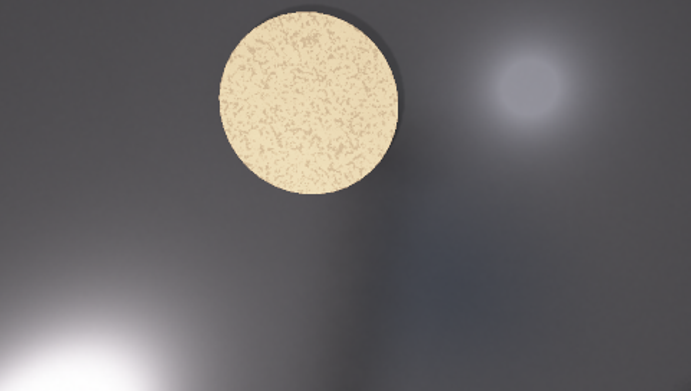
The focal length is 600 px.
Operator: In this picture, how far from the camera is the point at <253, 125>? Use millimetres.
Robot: 337
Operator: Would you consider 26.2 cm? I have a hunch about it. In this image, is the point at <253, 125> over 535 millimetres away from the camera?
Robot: no
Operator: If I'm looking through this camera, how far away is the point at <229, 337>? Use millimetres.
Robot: 371
